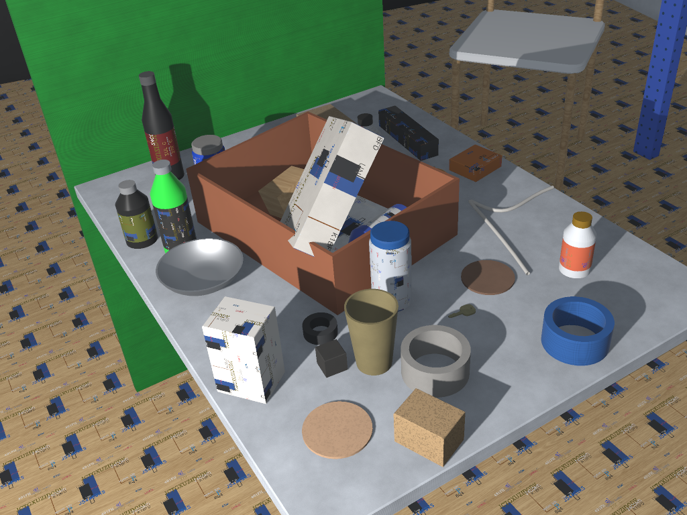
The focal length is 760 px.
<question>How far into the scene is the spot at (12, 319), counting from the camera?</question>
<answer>Roughly 225.9 centimetres from the viewpoint.</answer>
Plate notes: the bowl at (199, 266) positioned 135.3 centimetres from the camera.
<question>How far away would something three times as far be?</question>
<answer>That comes to 405.9 centimetres.</answer>
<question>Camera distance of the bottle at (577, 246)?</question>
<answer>The camera is 122.9 centimetres from the bottle at (577, 246).</answer>
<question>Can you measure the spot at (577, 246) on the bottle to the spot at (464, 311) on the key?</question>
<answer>I get 21.4 centimetres.</answer>
